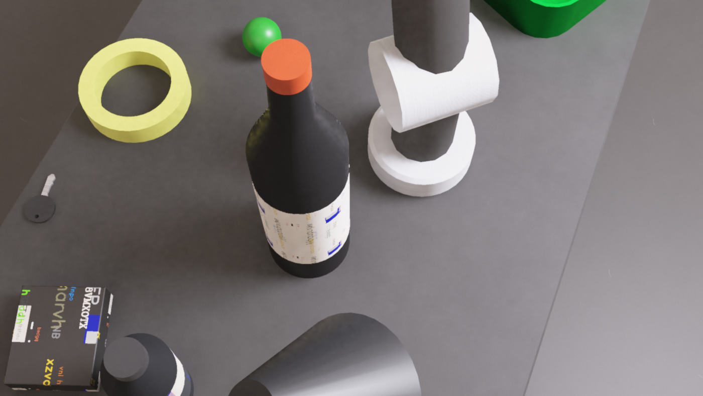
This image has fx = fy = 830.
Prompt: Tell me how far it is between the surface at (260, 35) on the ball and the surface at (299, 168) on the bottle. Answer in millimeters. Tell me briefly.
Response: Approximately 294 millimetres.

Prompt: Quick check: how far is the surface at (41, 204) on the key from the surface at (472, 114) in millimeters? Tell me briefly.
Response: 428 millimetres

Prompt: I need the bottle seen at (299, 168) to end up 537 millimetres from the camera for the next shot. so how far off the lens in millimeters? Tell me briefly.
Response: Estimated at 576 millimetres.

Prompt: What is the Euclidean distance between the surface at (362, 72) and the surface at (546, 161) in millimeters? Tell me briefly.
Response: Around 206 millimetres.

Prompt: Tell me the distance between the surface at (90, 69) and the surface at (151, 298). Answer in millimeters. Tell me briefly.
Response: ~244 millimetres

